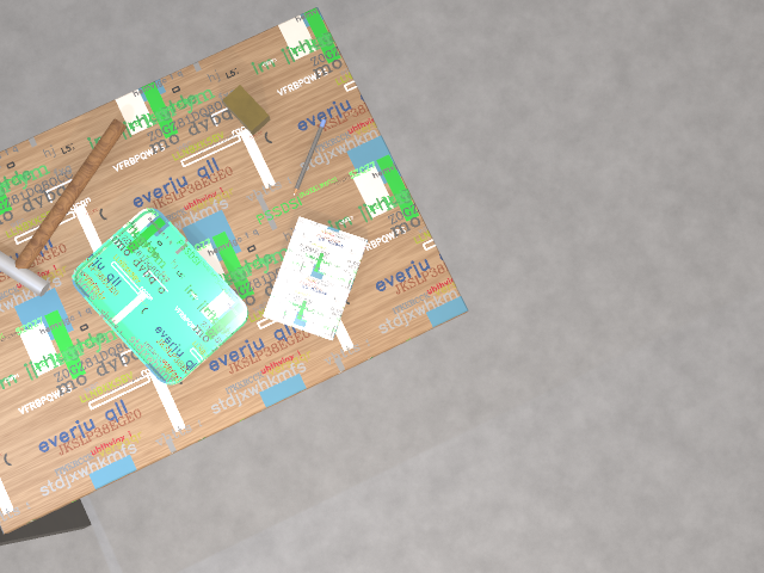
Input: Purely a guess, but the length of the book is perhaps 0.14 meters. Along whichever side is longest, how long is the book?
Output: It's 0.17 meters long.
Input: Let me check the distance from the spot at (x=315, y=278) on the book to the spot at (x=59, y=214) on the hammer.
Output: I get 0.44 meters.
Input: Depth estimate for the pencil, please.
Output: The camera is 2.1 meters from the pencil.
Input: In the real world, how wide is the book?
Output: Probably around 0.12 meters.
